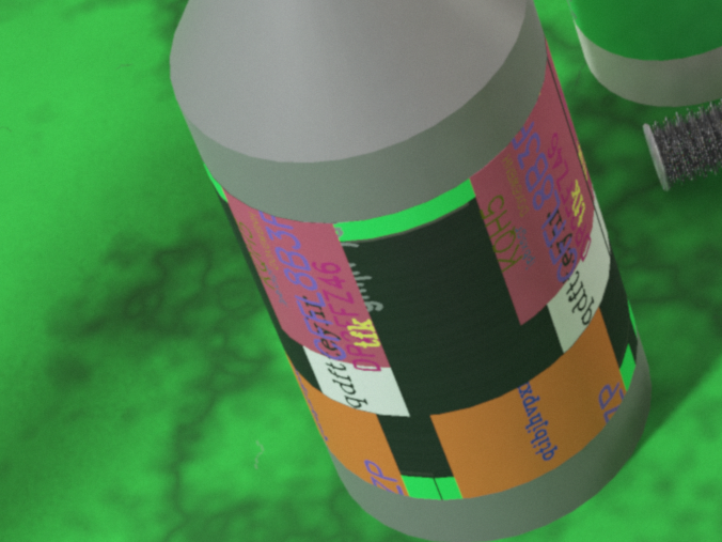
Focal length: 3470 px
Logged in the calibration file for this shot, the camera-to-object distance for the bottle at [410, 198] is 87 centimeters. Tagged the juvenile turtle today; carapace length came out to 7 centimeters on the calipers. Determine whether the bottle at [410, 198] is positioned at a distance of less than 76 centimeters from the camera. No.
